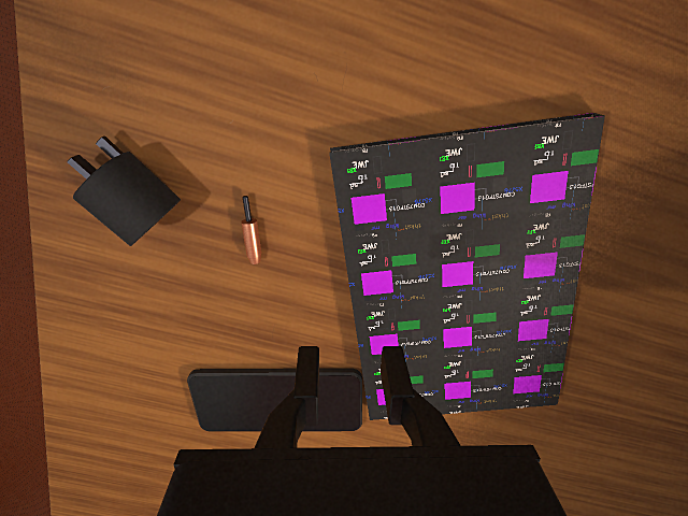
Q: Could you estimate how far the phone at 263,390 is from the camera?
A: Approx. 13.5 in.
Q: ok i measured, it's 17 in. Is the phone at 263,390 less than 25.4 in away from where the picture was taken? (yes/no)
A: Yes.
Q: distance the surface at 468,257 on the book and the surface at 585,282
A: Approx. 4.9 in.
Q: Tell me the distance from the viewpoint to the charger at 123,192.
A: Approx. 11.3 in.
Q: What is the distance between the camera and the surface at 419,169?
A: Approx. 12.2 in.
